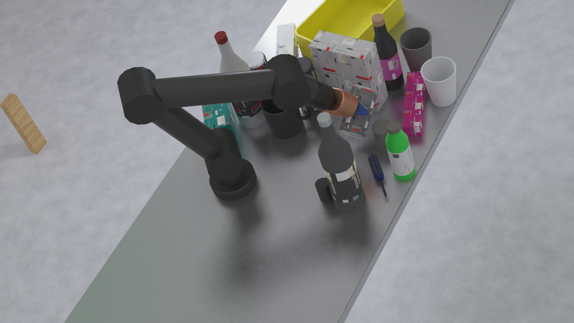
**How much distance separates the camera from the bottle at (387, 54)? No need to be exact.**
approximately 2.5 m

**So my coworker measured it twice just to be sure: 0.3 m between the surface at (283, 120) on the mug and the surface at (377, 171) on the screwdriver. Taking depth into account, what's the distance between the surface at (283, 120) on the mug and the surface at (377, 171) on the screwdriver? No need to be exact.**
0.3 m

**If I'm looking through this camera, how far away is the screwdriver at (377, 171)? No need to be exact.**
approximately 2.6 m

